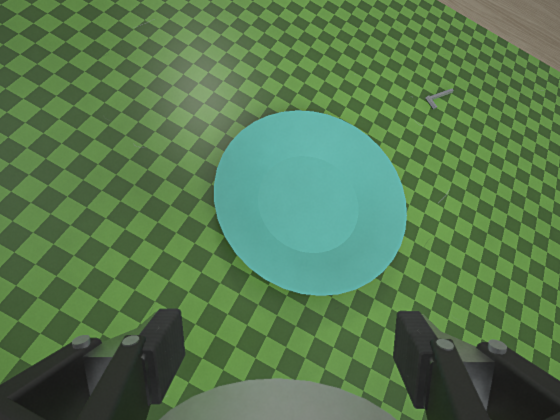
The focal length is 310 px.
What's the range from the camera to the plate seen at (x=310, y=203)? 248 mm
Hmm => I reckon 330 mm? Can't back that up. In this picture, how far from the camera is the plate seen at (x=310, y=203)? 248 mm
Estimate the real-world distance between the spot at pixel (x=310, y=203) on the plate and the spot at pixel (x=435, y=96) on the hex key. 188 mm
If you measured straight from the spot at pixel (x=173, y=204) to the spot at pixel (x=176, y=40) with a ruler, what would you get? 158 mm
